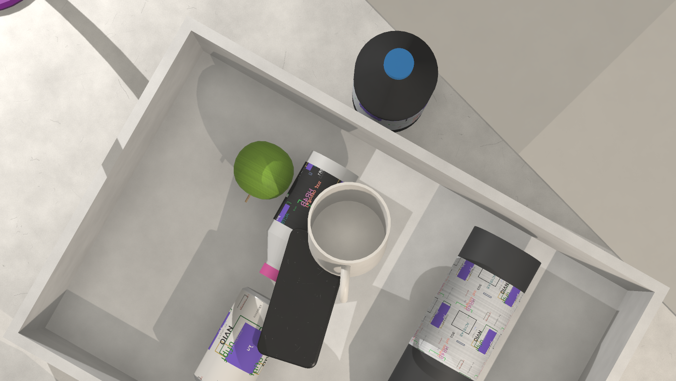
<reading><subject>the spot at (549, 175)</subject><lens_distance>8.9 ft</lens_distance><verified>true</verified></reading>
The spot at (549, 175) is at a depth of 8.9 ft.
